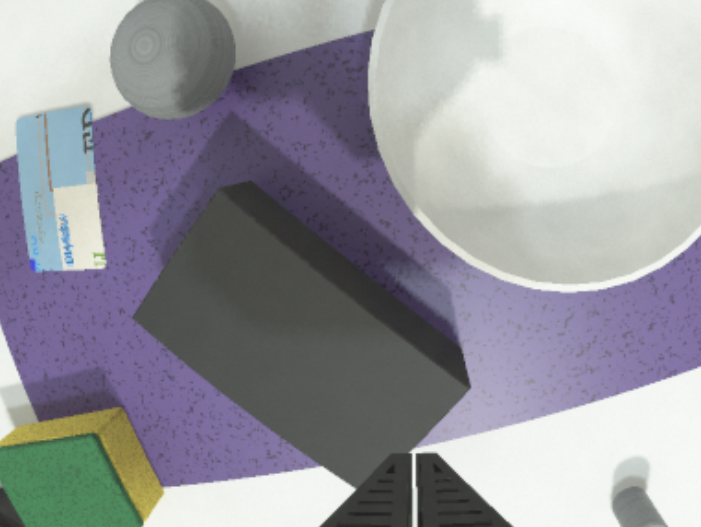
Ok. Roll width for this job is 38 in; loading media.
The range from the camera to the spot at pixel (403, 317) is 9.6 in.
